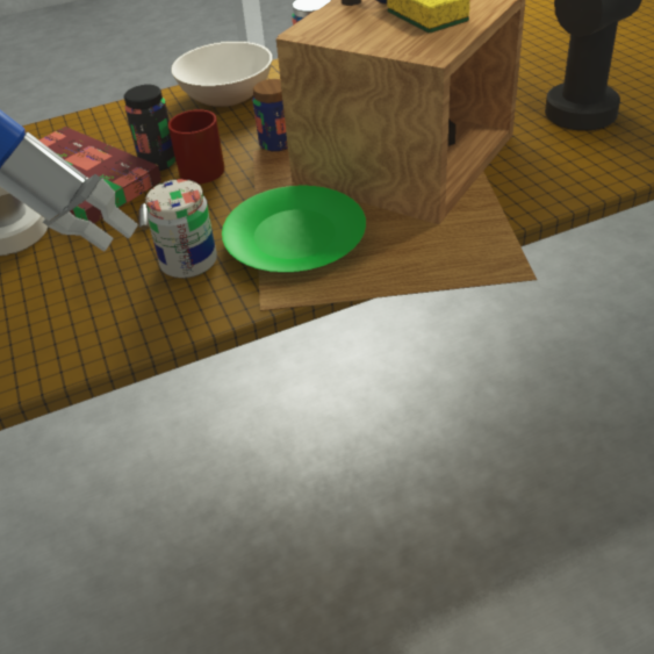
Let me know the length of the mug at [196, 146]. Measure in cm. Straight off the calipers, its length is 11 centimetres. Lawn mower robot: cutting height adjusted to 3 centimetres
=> Using the given value, 11 centimeters.
